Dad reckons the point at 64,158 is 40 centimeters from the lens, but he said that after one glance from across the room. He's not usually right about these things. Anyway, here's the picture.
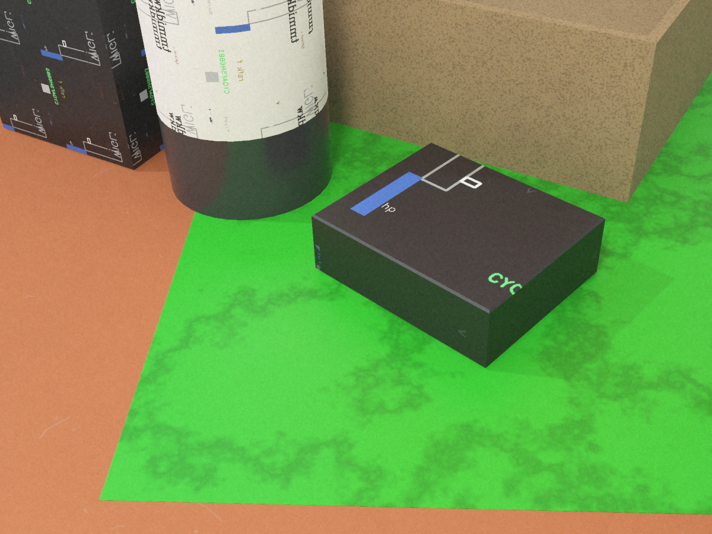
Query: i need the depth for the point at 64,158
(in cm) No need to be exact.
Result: 45 centimeters
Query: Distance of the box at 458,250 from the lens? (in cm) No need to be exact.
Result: 33 centimeters
